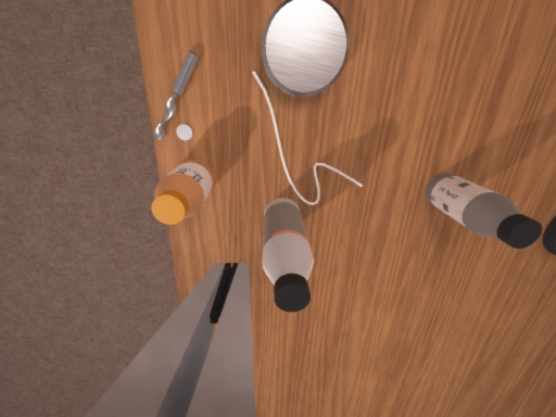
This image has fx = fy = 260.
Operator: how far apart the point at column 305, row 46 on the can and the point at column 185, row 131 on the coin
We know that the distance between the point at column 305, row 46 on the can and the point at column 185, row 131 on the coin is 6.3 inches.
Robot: 6.3 inches
